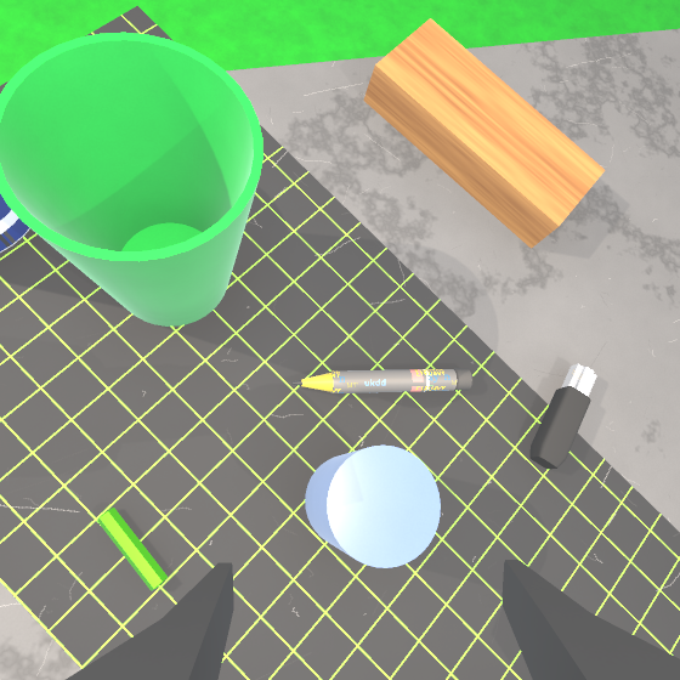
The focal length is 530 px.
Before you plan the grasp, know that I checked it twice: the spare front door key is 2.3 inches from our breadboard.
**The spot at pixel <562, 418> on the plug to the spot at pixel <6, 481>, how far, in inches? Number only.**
9.9

